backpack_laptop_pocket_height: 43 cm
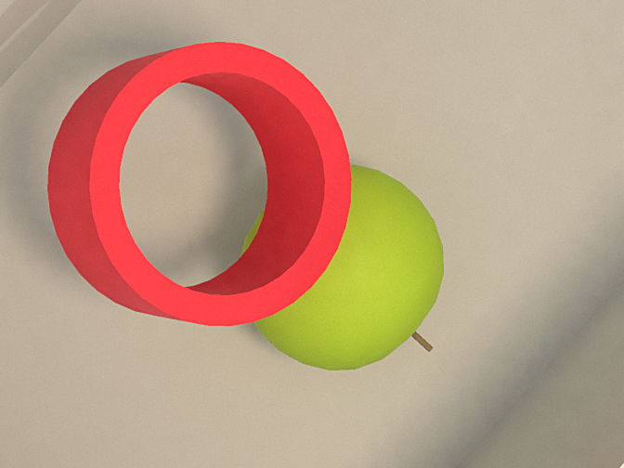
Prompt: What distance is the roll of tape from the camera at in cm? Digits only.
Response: 59

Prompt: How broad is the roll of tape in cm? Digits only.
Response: 11

